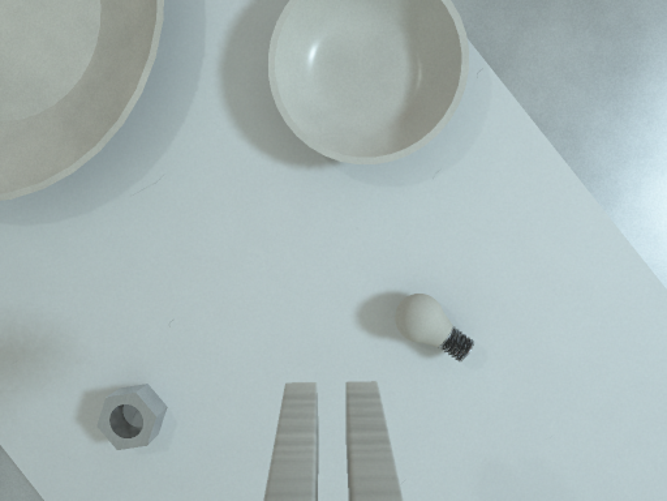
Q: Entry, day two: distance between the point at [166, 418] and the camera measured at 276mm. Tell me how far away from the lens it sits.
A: 276mm
